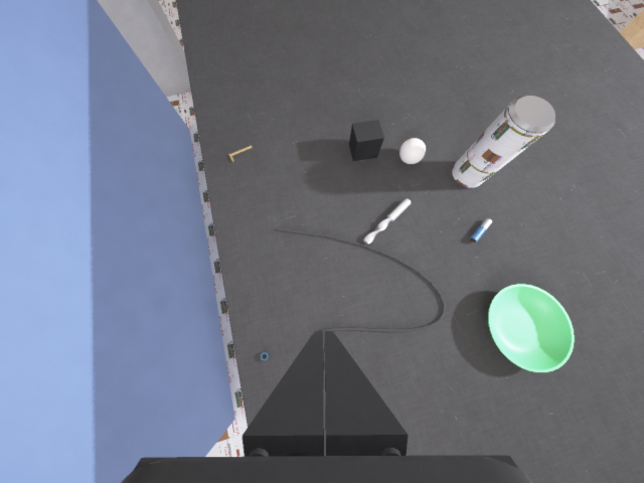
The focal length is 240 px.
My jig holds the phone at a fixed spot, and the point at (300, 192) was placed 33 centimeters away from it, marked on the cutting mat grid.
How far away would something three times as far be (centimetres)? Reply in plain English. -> That would be 99 cm.
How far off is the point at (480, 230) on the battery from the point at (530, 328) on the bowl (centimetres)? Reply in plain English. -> I get 12.6 cm.
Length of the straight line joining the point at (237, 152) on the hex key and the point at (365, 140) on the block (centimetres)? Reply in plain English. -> Straight line: 18.2 cm.
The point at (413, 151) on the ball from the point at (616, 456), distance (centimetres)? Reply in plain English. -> Straight line: 39.5 cm.
